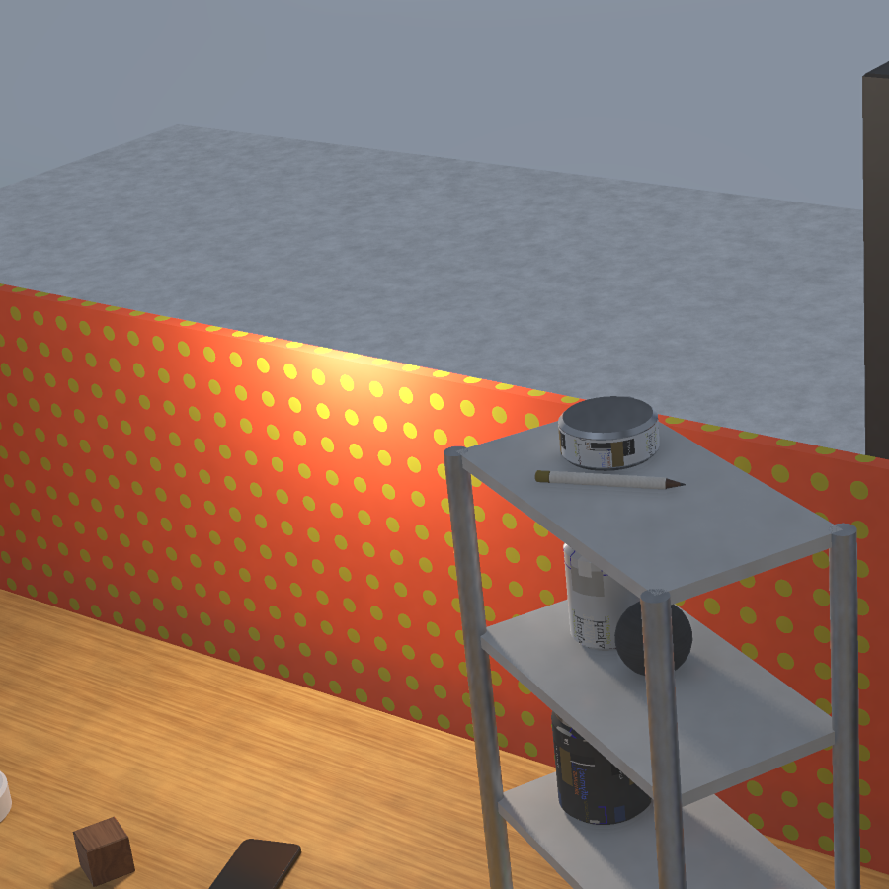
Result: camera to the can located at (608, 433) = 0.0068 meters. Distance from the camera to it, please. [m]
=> That 0.0068 meters doesn't fit this picture. I'd estimate 1.59 meters.
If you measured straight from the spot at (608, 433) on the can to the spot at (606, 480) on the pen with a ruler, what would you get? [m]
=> Roughly 0.04 meters
